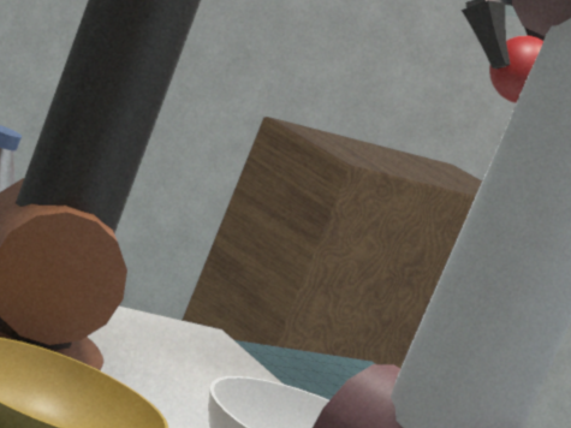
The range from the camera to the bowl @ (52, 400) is 5.5 ft.
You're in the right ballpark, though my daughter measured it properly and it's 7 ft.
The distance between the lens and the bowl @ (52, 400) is 7 ft.
